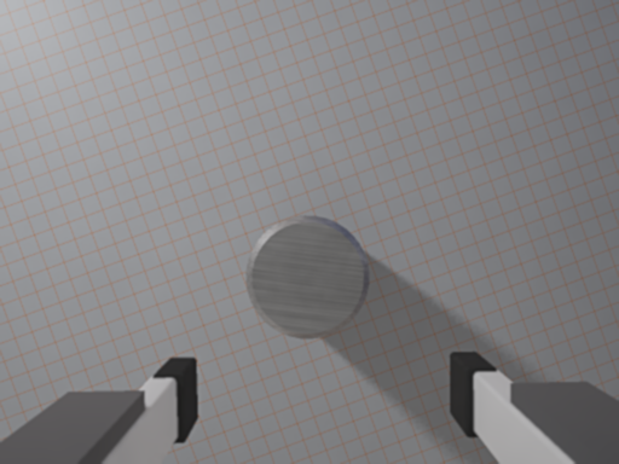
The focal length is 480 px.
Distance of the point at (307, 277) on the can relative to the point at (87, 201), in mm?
Roughly 215 mm.
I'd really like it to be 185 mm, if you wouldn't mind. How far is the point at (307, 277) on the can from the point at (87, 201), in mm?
Roughly 215 mm.
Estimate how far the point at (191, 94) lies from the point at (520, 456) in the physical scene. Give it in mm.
Roughly 356 mm.
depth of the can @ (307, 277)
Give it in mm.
Roughly 281 mm.
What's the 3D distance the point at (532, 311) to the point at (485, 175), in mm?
Roughly 119 mm.
